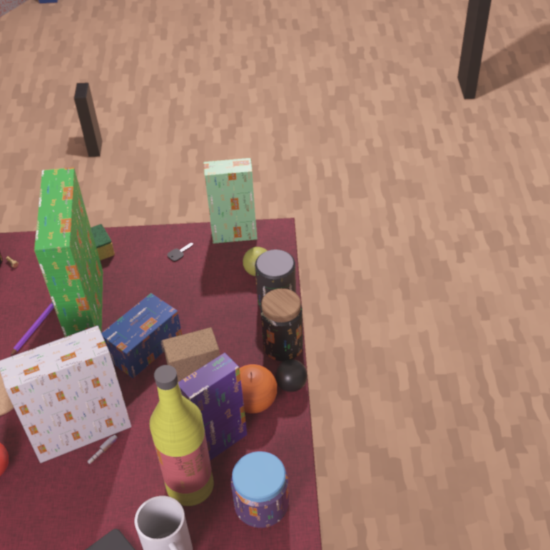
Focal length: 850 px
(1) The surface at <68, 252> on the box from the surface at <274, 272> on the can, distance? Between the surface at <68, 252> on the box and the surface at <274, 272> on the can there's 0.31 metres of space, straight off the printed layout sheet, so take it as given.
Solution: 0.31 metres
